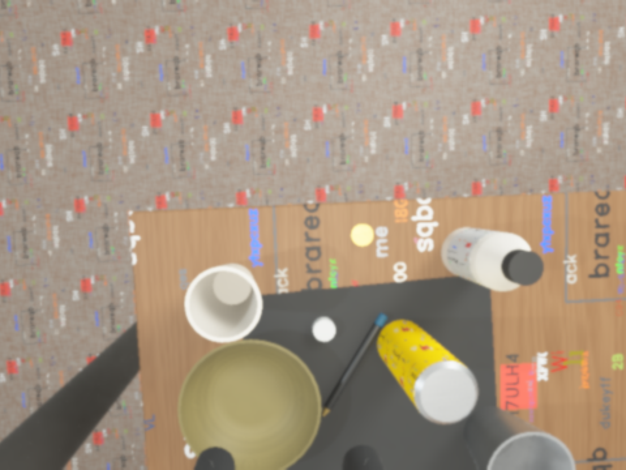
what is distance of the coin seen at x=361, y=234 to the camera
0.48 metres.
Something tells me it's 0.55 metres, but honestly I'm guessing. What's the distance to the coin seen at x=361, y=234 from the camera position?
0.48 metres.
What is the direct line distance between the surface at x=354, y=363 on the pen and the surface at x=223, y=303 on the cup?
0.16 metres.
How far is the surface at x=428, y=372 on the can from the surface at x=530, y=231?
0.23 metres.
